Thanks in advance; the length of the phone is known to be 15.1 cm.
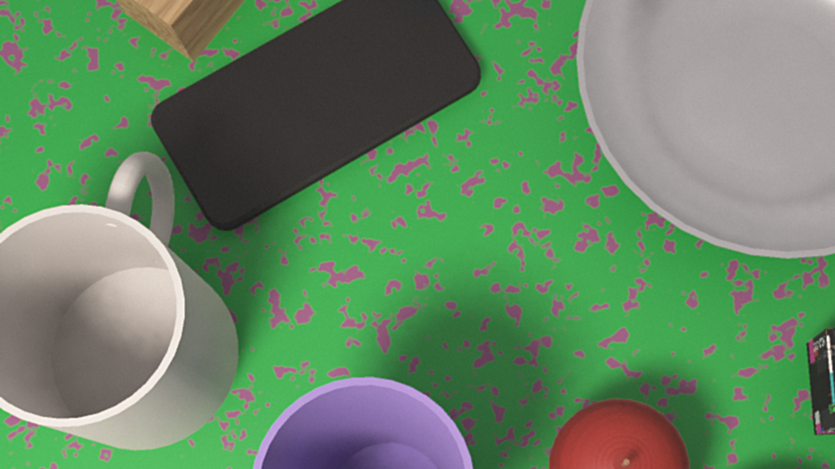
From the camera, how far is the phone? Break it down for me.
Actual size = 15.1 cm, as given
Opposite edges: (181, 175), (450, 19)
Size in the image = √((450 − 181)² + (175 − 19)²) = 311 px
Focal length ≈ 1240 px
Depth = focal length × actual size ÷ size in the image = 1240 × 15.1 ÷ 311 = 60.2 cm
